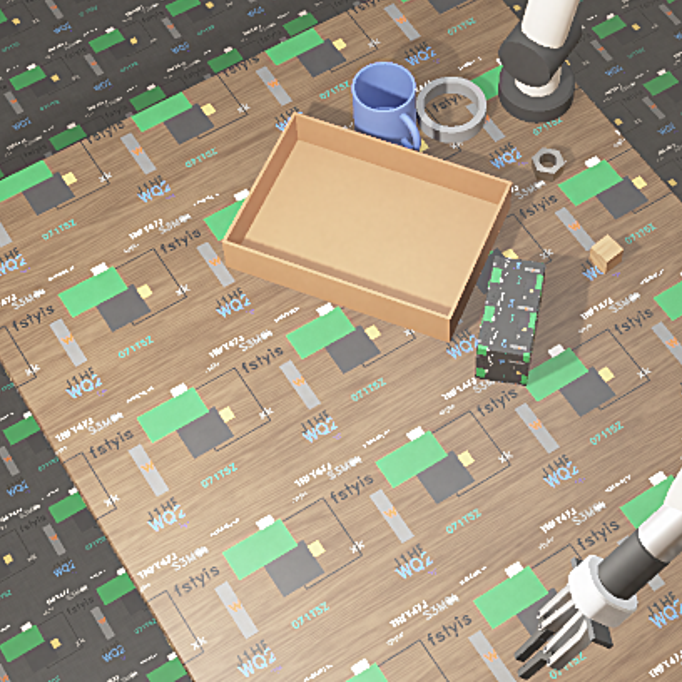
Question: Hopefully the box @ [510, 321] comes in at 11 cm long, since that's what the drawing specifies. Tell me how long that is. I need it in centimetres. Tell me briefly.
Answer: Estimated 15 cm.

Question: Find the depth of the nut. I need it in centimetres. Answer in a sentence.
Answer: Its depth is about 222 cm.

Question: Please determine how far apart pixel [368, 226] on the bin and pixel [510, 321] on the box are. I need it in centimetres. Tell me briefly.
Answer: Estimated: 27 cm.

